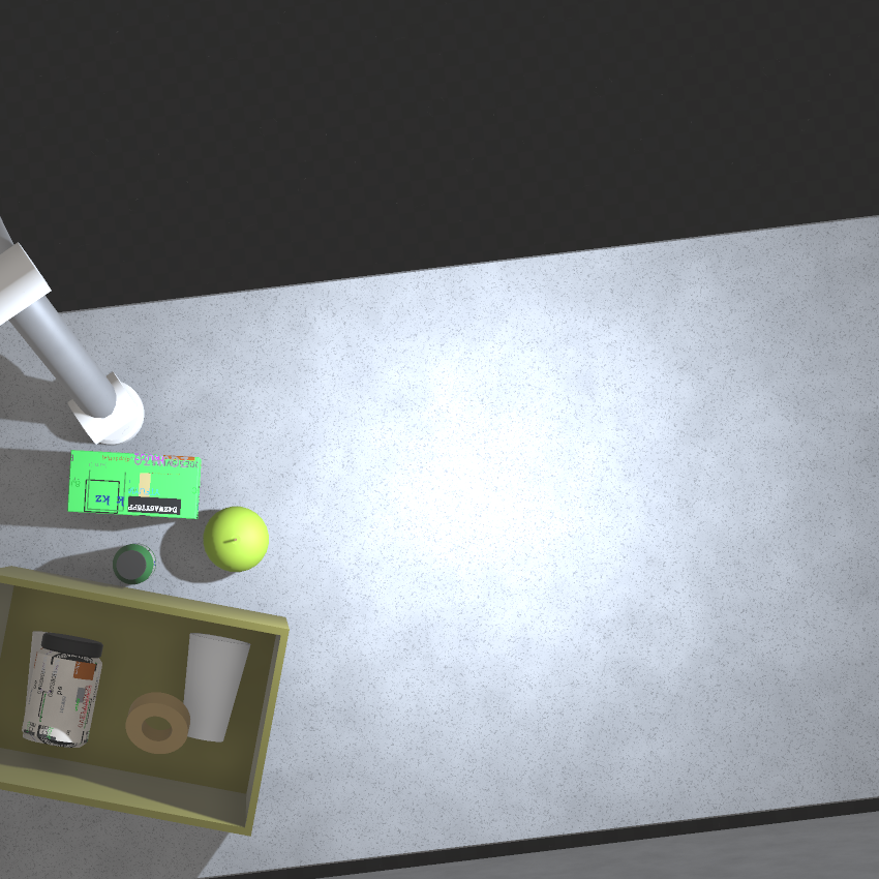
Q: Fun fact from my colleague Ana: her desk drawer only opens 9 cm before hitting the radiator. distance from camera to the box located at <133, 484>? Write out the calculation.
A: Real size ≈ 13.4 cm
Endpoints: (70, 480), (199, 488)
Size in the image = √((199 − 70)² + (488 − 480)²) = 129 px
Focal length ≈ 1850 px
Depth = focal length × real size / size in the image = 1850 × 13.4 / 129 = 192.2 cm
